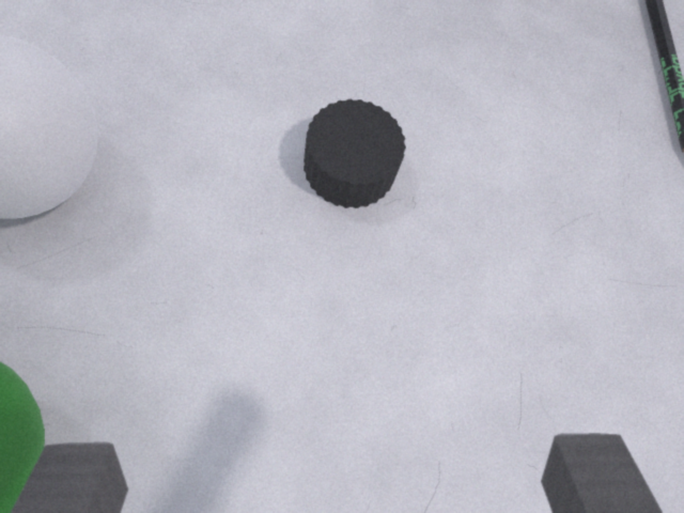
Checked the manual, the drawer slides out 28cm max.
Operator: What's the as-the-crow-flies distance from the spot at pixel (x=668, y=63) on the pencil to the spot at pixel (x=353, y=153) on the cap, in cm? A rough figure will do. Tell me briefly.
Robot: They're about 16cm apart.
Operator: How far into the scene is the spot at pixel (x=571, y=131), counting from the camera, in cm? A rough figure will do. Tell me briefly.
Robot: The depth is 24cm.
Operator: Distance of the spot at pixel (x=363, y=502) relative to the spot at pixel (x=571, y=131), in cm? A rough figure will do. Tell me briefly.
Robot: They're about 17cm apart.
